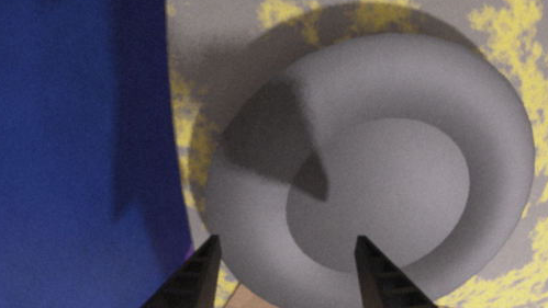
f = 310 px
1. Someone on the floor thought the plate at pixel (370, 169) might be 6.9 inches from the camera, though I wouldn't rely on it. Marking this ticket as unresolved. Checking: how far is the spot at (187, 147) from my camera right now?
~6 inches
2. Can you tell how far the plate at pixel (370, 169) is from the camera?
~5.8 inches
